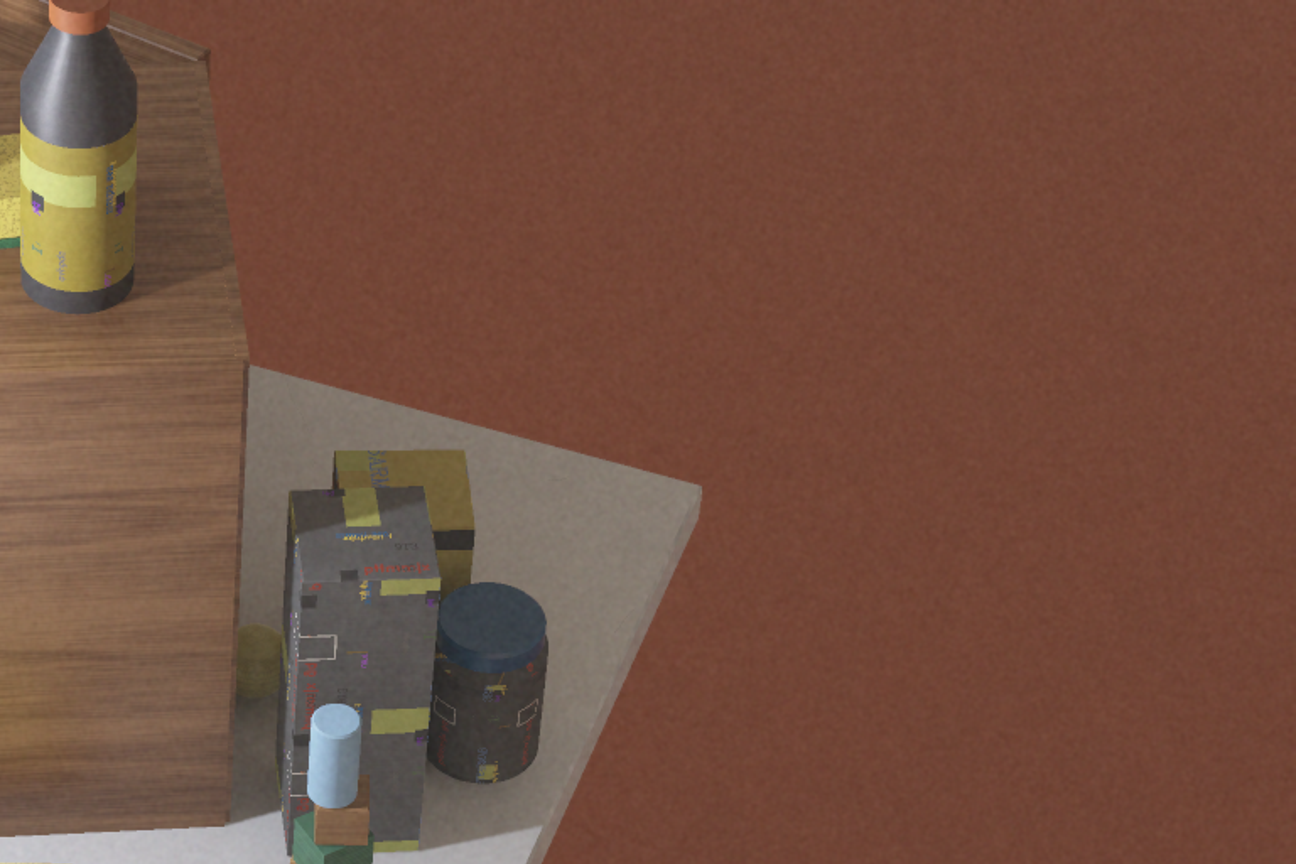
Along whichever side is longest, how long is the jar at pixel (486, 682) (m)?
0.11 metres

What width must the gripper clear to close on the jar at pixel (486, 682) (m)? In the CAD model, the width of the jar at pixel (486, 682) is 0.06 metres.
0.06 metres

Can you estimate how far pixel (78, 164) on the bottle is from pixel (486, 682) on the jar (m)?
0.4 metres

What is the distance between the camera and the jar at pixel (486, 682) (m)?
2.46 metres

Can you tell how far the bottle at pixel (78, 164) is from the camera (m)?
2.21 metres

